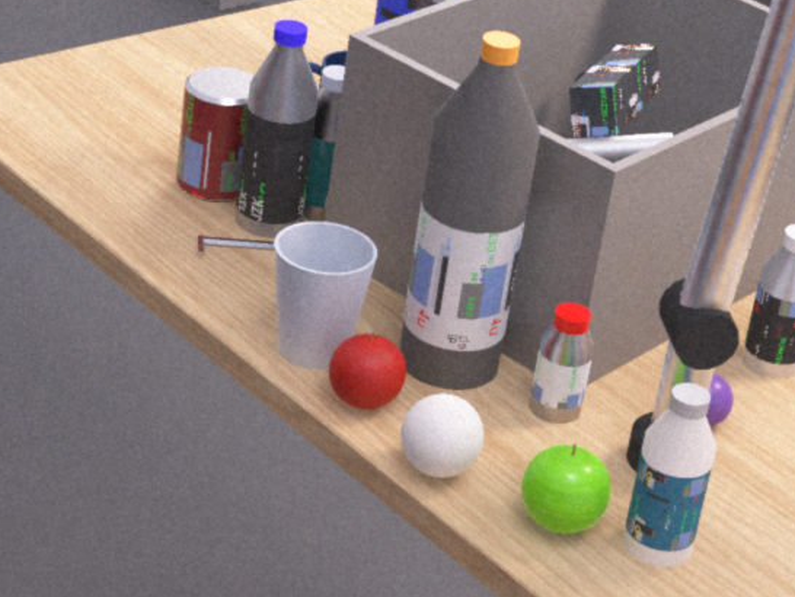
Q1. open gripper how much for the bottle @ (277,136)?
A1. approximately 0.06m

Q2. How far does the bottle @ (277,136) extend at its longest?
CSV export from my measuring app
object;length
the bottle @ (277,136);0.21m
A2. 0.21m

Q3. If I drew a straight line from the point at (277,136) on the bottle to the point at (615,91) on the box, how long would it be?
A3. approximately 0.31m

